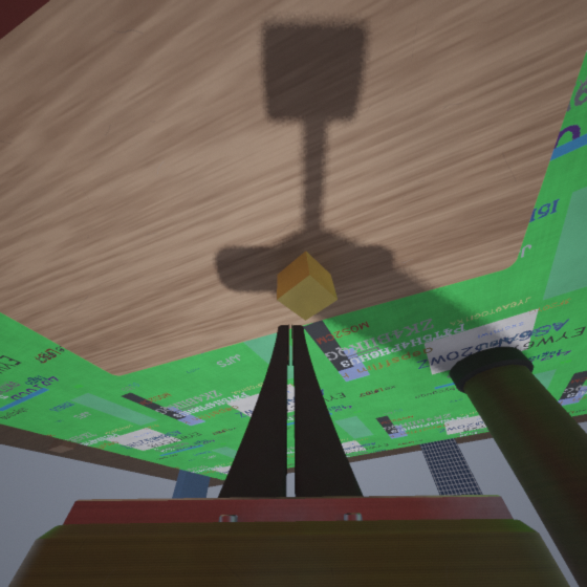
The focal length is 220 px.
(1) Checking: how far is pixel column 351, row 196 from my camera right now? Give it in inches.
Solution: 6.1 inches
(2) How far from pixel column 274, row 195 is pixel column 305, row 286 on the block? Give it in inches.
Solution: 2.6 inches
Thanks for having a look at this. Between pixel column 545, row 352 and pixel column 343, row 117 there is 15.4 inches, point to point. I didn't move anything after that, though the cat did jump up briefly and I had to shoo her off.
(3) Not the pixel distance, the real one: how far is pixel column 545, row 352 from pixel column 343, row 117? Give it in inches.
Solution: 15.4 inches
